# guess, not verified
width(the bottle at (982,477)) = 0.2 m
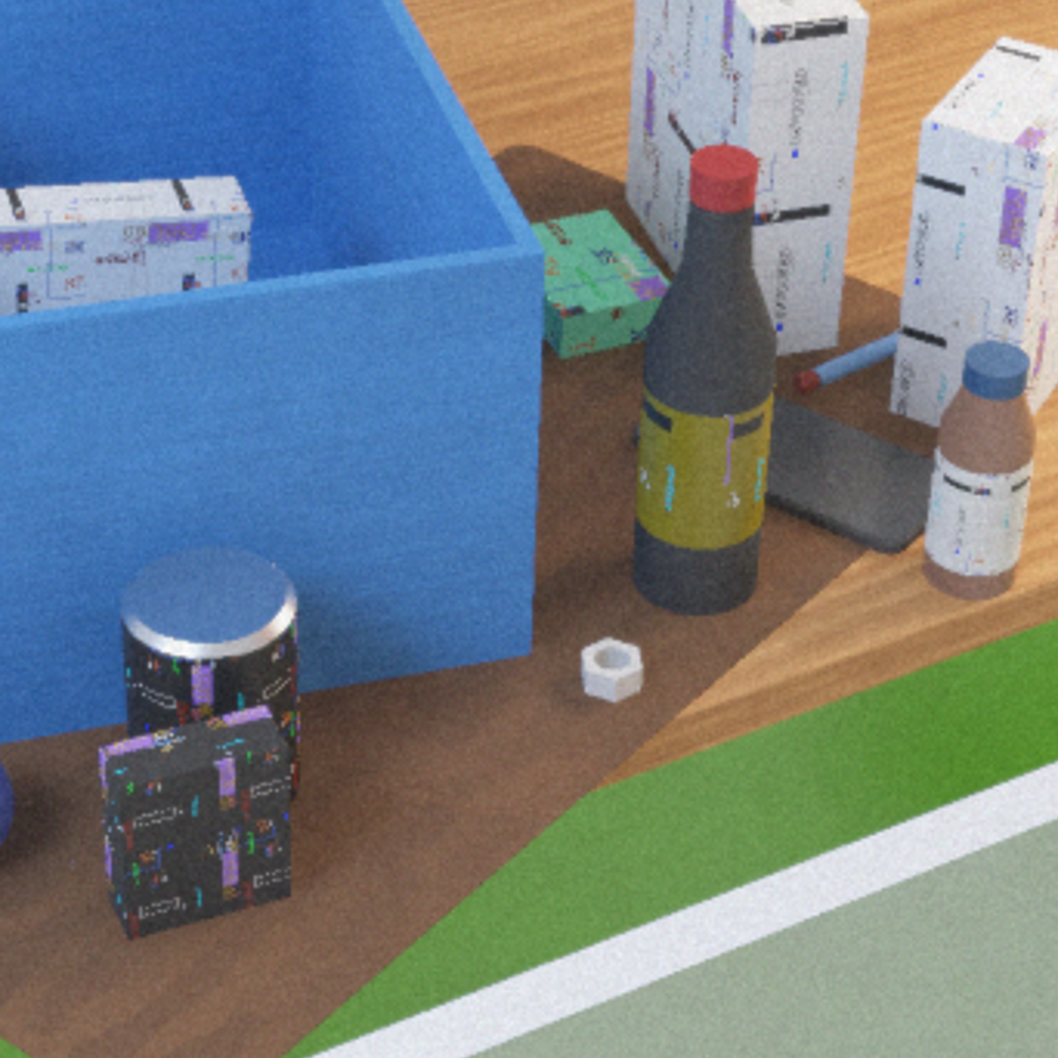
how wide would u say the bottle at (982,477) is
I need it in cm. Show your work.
Depth ≈ 148.7 cm
Endpoints: (934, 464), (1029, 476)
Apparent size = √((1029 − 934)² + (476 − 464)²) = 96 px
Focal length ≈ 3190 px
Physical size = depth × apparent size ÷ focal length = 148.7 × 96 ÷ 3190 = 4.5 cm
